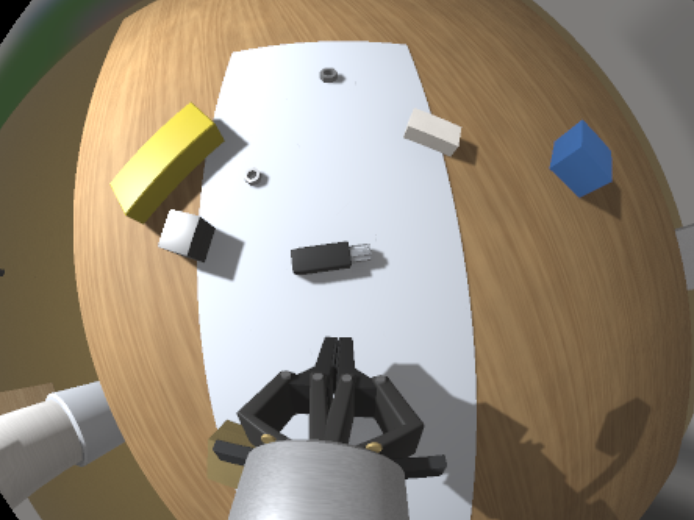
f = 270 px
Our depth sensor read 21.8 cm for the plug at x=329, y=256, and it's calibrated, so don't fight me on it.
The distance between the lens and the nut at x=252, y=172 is 24.2 cm.
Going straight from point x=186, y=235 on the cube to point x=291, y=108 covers 17.9 cm.
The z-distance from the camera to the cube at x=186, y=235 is 19.7 cm.
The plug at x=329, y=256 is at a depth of 21.8 cm.
